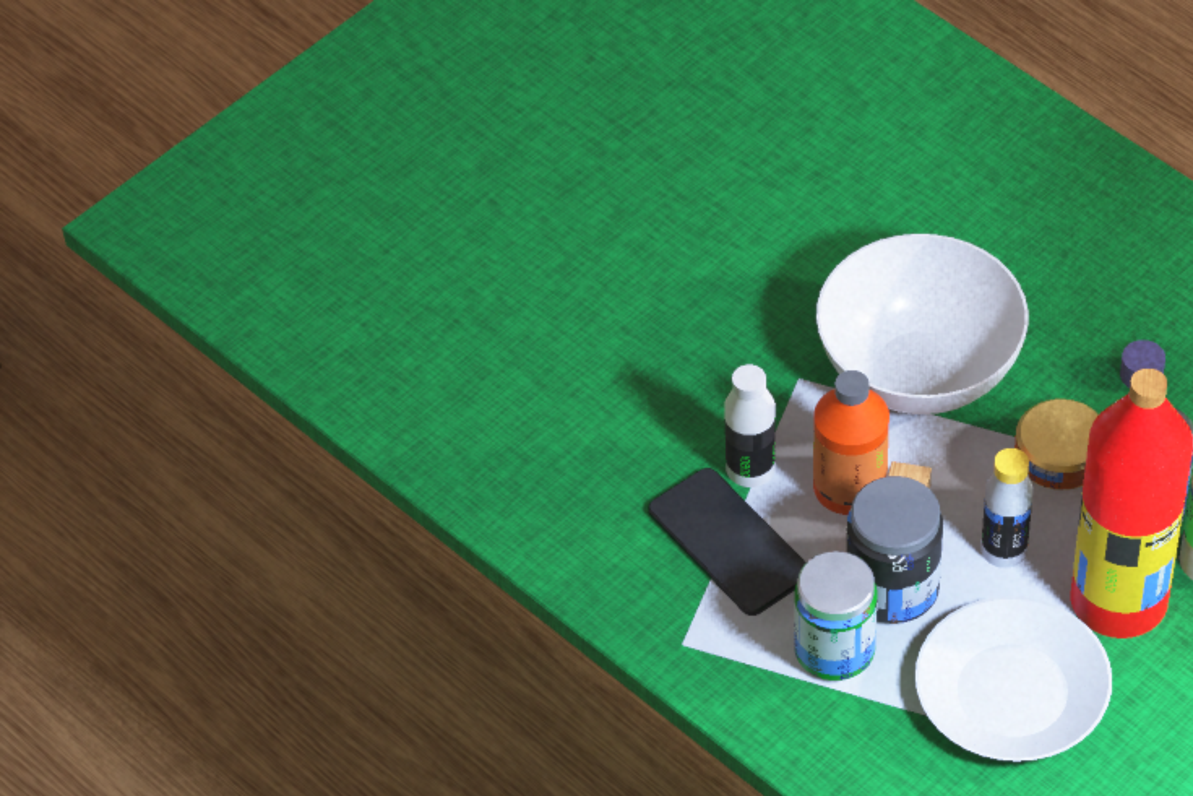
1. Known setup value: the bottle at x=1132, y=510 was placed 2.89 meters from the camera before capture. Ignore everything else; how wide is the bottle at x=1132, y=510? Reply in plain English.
The bottle at x=1132, y=510 has a width of 0.09 meters.
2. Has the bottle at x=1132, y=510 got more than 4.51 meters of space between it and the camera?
No
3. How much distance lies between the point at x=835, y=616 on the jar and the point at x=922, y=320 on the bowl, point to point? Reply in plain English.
The segment joining the point at x=835, y=616 on the jar and the point at x=922, y=320 on the bowl has a length of 0.43 meters.
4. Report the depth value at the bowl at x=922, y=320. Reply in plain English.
The range from the camera to the bowl at x=922, y=320 is 3.25 meters.
